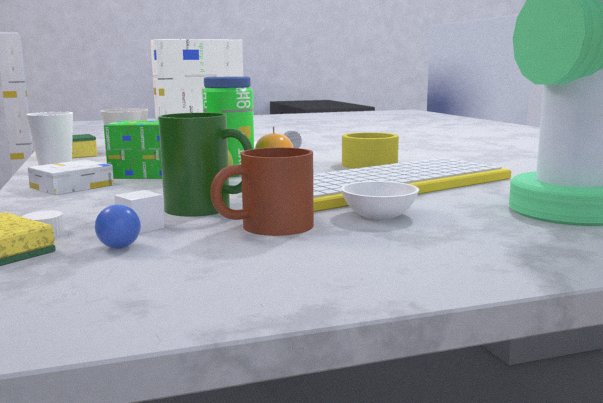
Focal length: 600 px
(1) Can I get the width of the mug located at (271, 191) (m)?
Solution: 0.1
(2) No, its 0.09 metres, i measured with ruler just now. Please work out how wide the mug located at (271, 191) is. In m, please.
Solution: 0.09
